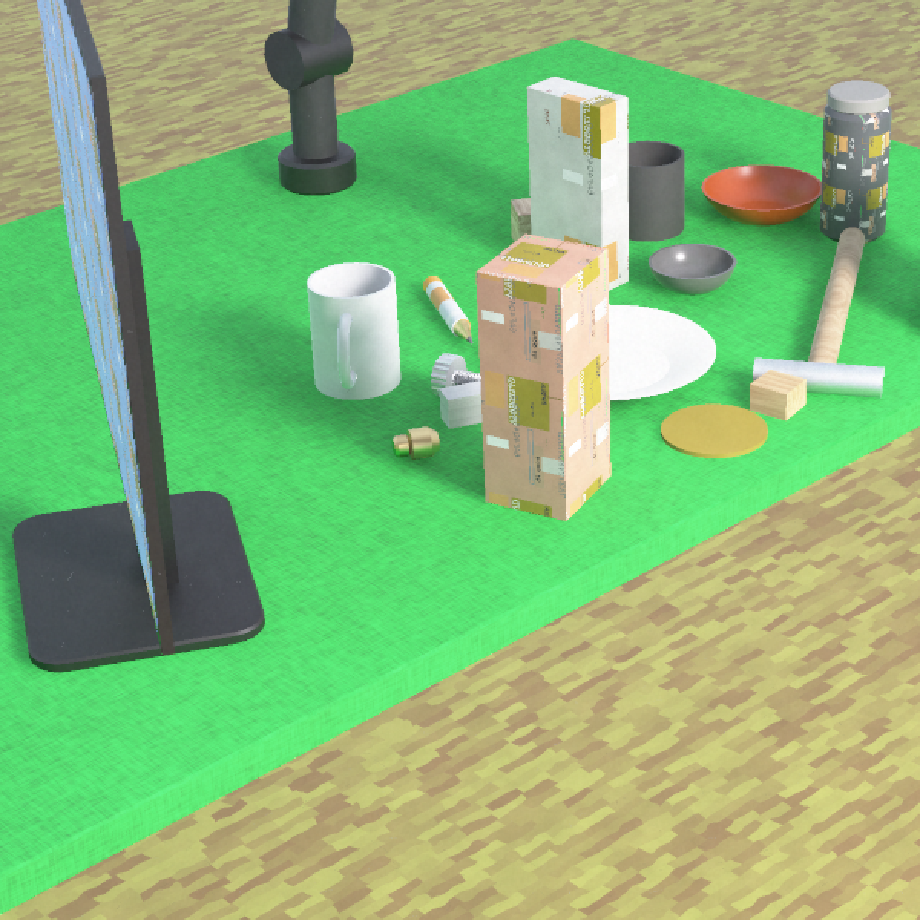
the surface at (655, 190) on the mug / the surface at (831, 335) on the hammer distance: 1 foot
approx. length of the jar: 0.5 feet
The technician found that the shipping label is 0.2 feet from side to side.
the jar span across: 0.2 feet
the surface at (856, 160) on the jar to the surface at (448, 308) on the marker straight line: 1.4 feet
